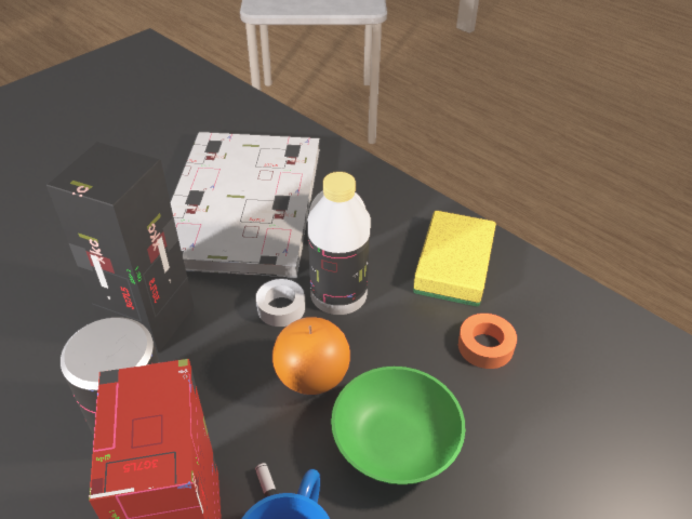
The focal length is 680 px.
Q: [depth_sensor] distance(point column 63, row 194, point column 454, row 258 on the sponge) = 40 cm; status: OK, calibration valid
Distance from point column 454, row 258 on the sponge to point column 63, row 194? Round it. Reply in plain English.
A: That's given as 40 cm.
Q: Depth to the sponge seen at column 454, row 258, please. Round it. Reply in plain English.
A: It's 74 cm away.
